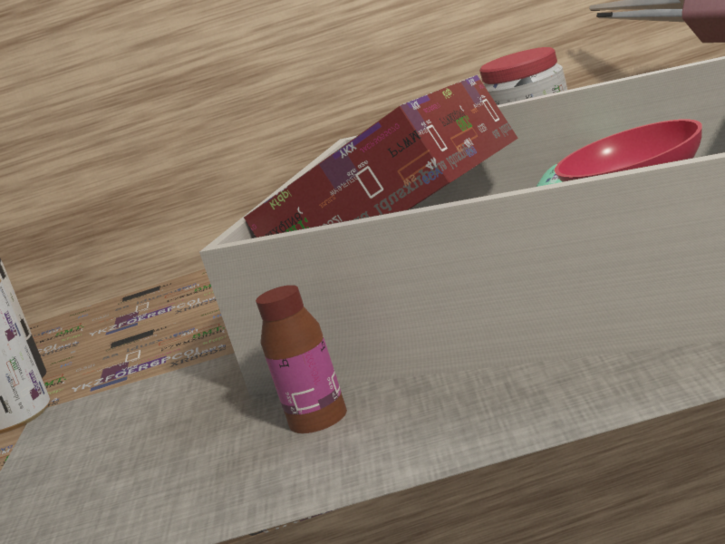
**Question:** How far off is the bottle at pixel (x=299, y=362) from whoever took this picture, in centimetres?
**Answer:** about 74.2 cm

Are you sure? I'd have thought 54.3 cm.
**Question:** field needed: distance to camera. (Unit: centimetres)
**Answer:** about 74.2 cm

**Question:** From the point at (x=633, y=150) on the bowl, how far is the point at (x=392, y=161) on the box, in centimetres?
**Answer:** about 18.3 cm

